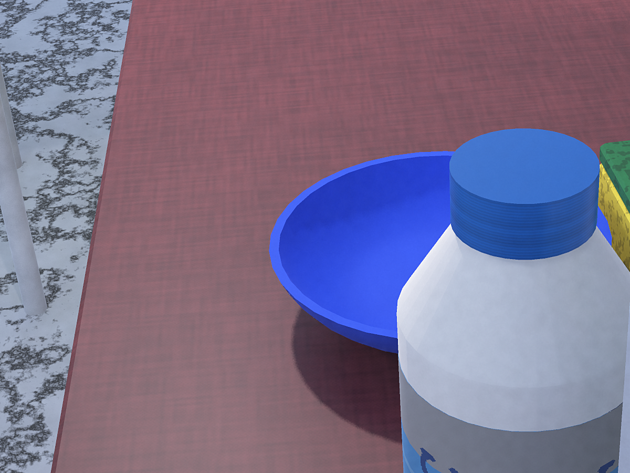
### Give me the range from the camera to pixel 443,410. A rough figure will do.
28 cm

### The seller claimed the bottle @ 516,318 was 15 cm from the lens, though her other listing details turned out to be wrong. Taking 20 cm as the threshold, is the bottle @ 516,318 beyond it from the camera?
yes

